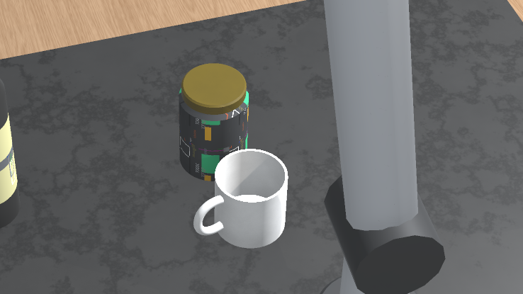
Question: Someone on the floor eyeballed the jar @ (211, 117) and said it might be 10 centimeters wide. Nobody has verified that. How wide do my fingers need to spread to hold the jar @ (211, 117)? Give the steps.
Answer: Distance from the camera ~ 161.5 cm
Endpoints: (179, 122), (247, 122)
Size in pixels = 247 - 179 = 68 px
Focal length ~ 1390 px
Physical size = distance from the camera * size in pixels / focal length = 161.5 * 68 / 1390 = 7.9 cm
